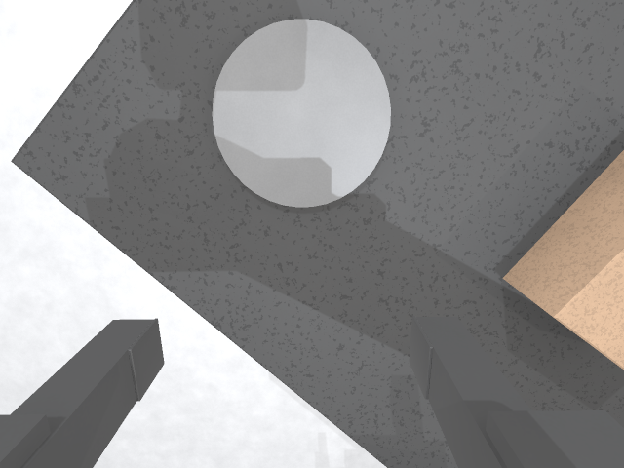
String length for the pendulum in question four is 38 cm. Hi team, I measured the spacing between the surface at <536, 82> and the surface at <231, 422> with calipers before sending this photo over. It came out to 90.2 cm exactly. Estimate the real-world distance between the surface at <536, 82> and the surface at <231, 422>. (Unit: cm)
90.2 cm
